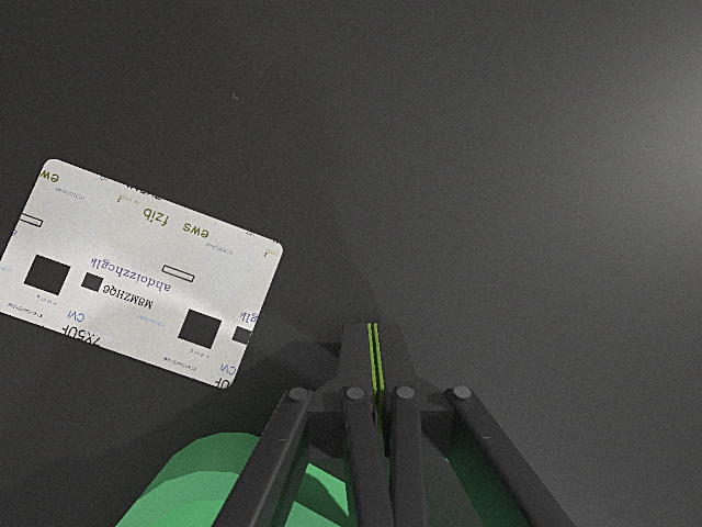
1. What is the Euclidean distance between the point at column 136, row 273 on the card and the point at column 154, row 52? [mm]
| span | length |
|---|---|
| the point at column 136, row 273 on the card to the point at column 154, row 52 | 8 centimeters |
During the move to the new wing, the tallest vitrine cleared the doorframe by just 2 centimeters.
80 mm
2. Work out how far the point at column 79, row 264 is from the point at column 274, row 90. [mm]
Approximately 92 mm
